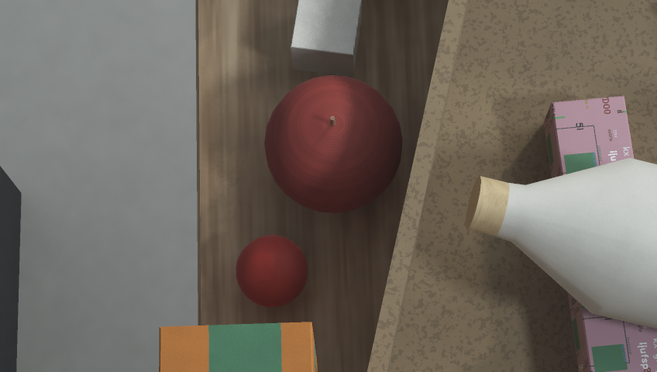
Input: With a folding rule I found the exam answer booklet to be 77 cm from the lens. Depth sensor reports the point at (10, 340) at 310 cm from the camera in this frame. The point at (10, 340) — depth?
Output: 310 cm
